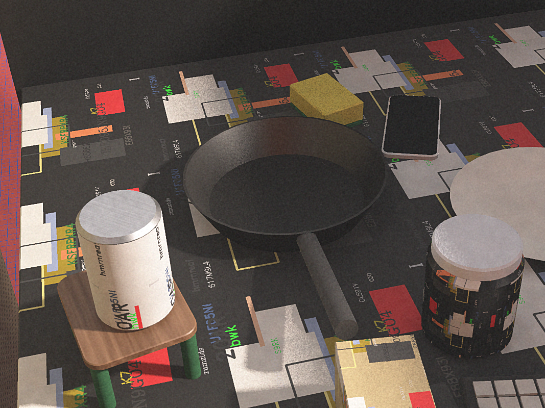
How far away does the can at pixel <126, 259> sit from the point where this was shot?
0.717m
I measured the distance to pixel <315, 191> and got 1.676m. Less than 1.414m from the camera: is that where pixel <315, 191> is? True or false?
false
